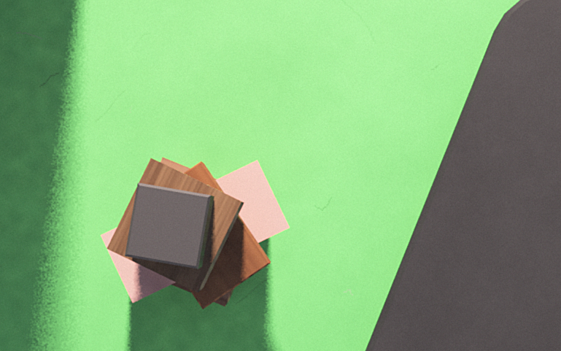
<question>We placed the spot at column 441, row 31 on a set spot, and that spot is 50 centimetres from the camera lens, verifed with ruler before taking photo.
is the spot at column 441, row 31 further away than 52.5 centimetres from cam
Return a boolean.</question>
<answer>False</answer>
